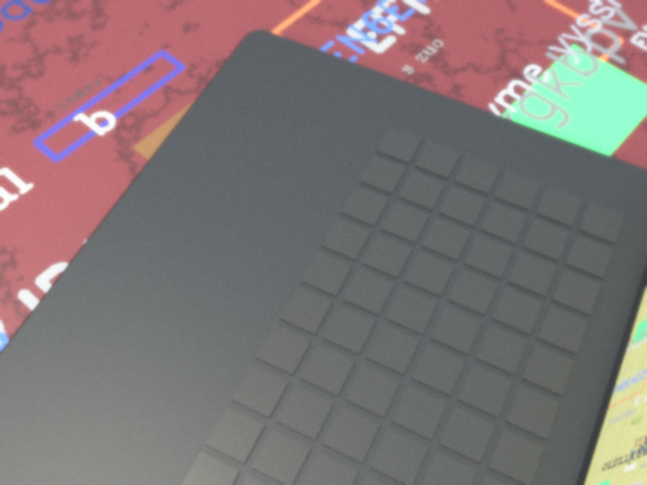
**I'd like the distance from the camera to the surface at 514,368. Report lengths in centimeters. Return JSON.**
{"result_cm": 30.6}

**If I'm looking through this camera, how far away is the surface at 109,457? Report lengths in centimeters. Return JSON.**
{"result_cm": 28.6}

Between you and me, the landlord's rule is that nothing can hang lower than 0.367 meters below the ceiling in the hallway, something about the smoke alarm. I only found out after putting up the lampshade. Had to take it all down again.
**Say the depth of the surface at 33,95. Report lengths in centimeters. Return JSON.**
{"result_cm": 39.3}

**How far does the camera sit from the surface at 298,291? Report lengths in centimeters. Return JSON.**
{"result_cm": 32.3}

